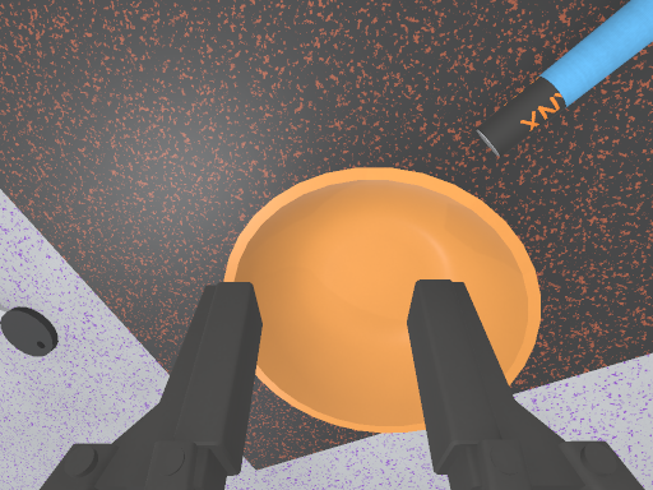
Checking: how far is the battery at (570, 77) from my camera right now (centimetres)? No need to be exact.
Approximately 9 cm.
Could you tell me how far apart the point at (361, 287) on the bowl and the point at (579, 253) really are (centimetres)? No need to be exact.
Somewhere around 7 cm.
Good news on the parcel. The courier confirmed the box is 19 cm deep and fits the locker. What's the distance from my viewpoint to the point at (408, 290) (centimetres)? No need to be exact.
12 cm, roughly.
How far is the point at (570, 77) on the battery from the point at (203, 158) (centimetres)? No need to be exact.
Approximately 10 cm.
